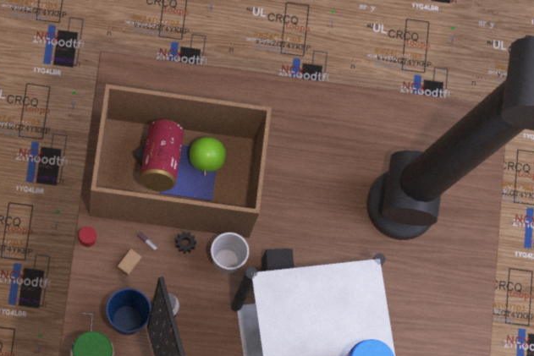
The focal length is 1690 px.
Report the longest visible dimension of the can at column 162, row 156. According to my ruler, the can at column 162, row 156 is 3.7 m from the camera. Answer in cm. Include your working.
Depth = 370.0 cm (as stated)
Endpoints: (156, 190), (168, 120)
Size in pixels = sqrt((168 - 156)^2 + (190 - 120)^2) = 71 px
Actual size = depth * size in pixels / focal length = 370.0 * 71 / 1690 = 15.5 cm
